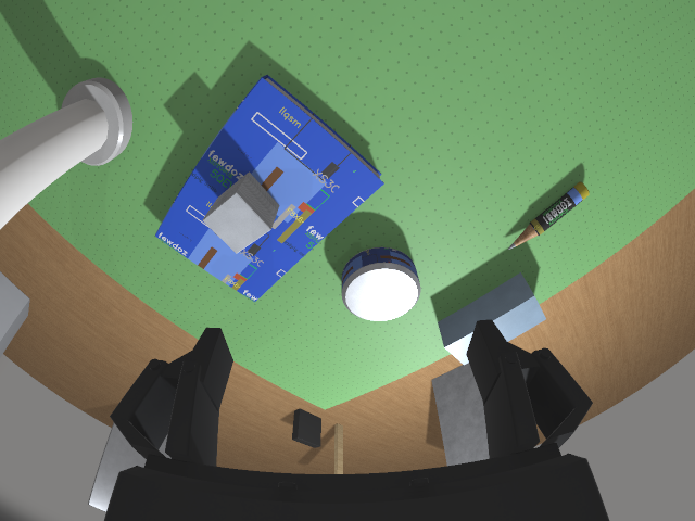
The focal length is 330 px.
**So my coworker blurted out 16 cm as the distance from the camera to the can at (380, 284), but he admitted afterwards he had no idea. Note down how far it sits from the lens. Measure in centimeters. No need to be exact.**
33 cm

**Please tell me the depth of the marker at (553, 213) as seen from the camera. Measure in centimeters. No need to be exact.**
30 cm

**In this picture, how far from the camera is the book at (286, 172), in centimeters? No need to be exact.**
27 cm

